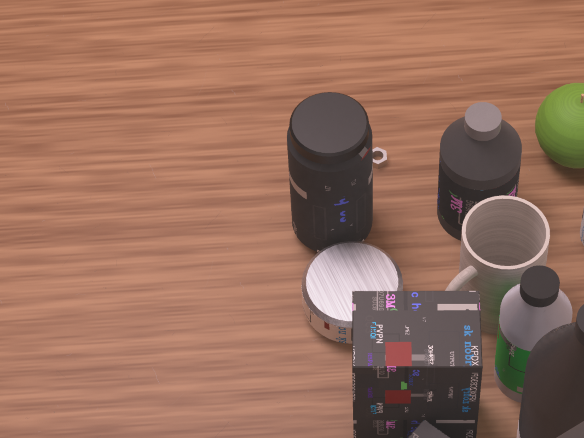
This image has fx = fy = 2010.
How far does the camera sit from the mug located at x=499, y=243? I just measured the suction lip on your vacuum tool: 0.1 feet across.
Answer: 5.5 feet
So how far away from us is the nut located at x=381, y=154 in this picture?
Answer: 5.8 feet
